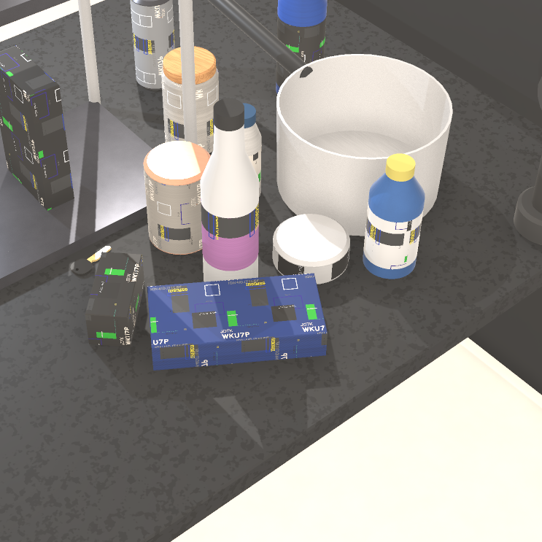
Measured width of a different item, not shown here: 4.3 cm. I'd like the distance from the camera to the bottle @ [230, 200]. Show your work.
Actual size: about 5.8 cm
Endpoints: (200, 190), (258, 190)
Size in pixels = 258 - 200 = 58 px
Focal length: about 1160 px
Distance = focal length * actual size / size in pixels = 1160 * 5.8 / 58 = 116.0 cm
